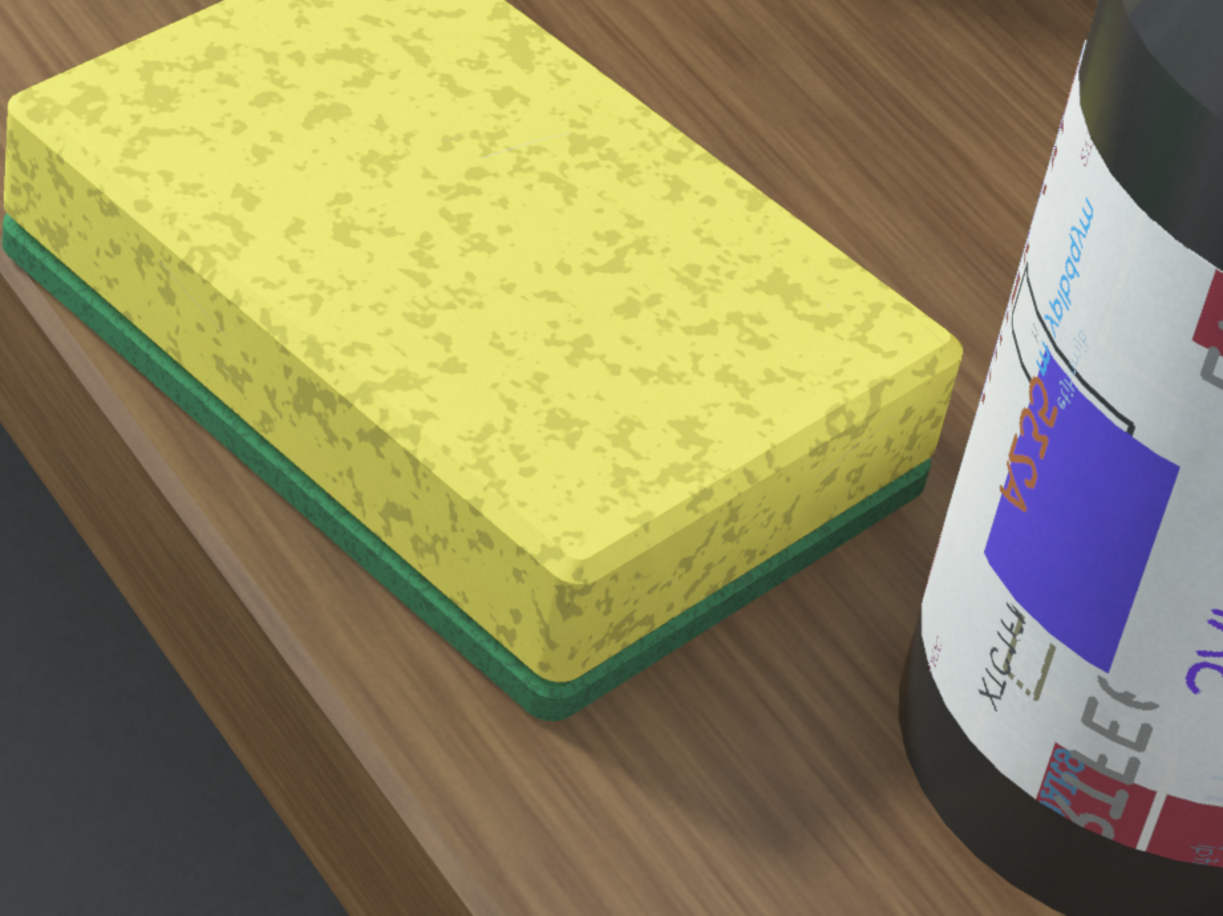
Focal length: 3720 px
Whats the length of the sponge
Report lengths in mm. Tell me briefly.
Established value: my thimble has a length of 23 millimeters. My estimate is 110 millimeters.
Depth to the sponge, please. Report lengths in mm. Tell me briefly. Depth: 458 millimeters.
